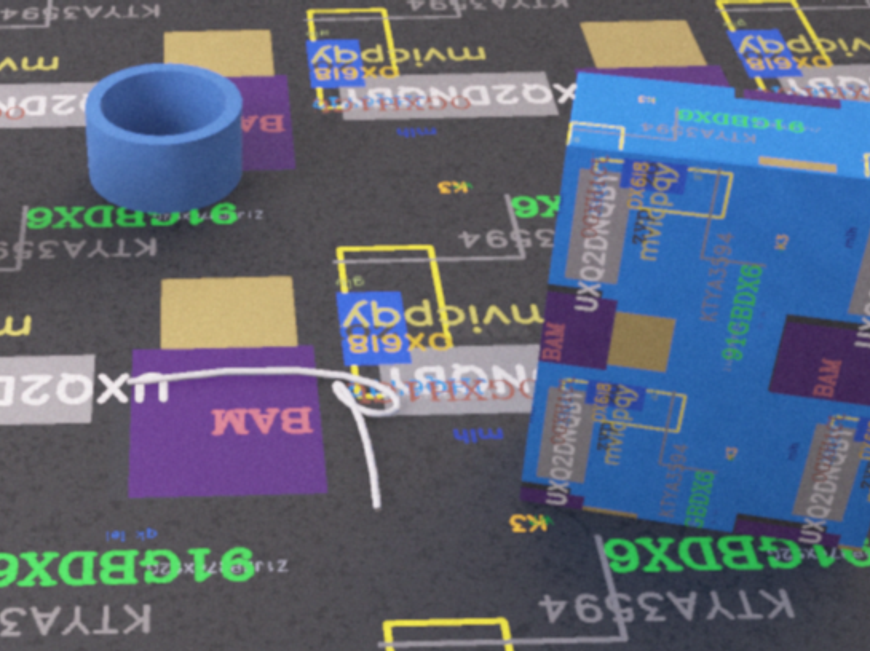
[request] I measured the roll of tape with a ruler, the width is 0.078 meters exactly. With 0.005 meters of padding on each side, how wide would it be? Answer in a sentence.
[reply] That would be 0.088 meters.
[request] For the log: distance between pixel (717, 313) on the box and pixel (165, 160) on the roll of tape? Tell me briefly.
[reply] 0.317 meters
